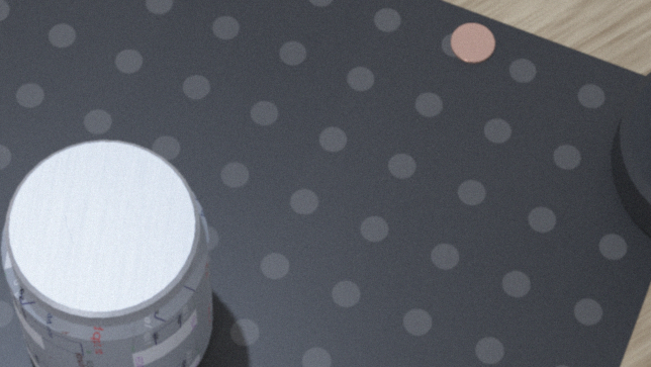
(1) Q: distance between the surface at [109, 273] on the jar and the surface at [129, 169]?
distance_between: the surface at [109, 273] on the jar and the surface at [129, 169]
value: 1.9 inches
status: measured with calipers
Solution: 1.9 inches
